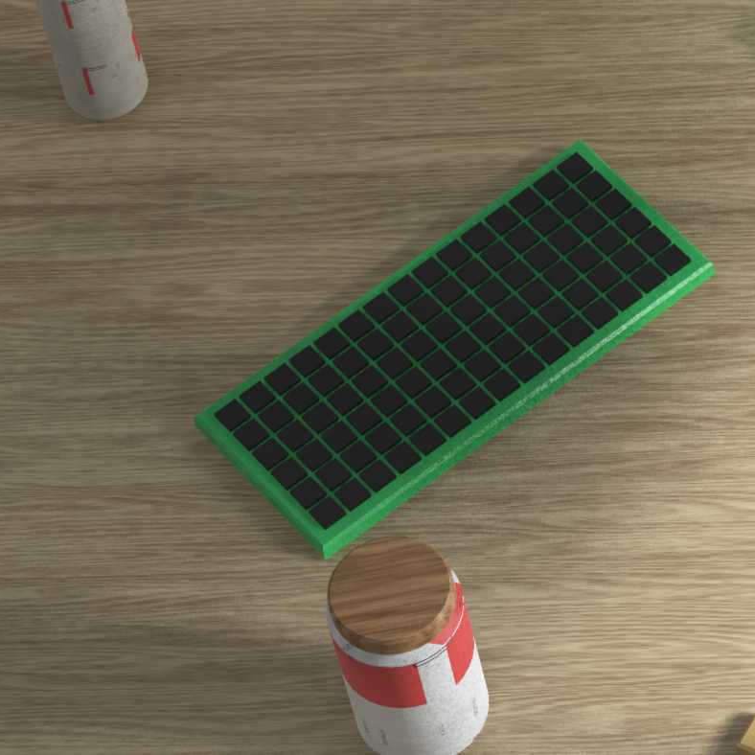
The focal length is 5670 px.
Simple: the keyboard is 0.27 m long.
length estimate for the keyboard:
0.27 m
